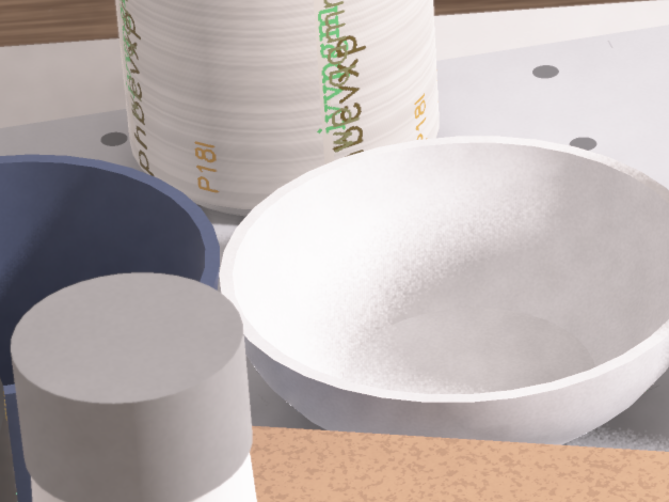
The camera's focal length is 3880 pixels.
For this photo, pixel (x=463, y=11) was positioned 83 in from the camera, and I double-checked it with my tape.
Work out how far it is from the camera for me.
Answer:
83 in.
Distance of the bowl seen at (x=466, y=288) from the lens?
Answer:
Roughly 30.8 in.
